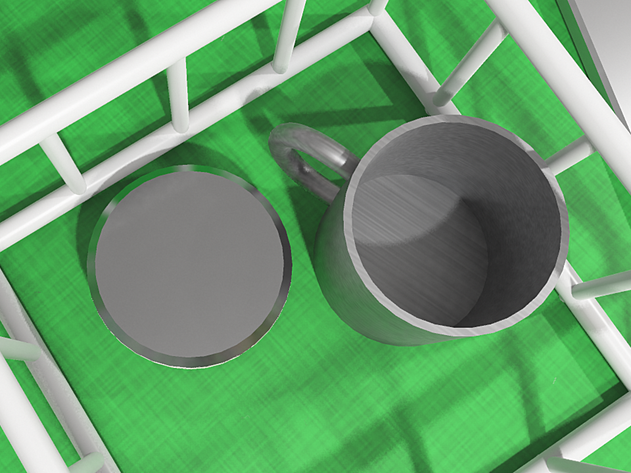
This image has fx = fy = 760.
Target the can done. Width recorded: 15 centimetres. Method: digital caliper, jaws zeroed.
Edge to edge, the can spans 15 centimetres.
